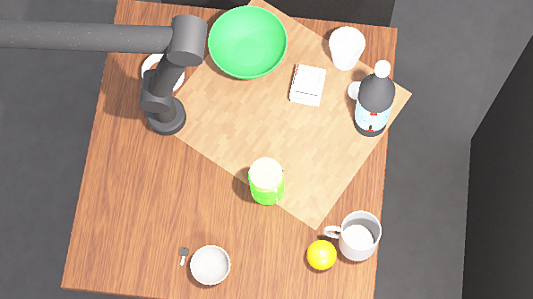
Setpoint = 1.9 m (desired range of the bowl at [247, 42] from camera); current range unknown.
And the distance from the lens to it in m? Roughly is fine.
about 2 m
